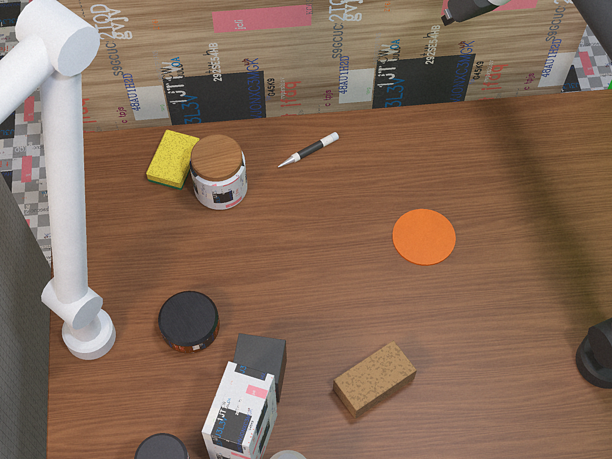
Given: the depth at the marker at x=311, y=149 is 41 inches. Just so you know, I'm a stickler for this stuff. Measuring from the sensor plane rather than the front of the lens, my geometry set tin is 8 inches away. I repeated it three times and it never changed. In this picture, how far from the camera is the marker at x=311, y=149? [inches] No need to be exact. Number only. 41
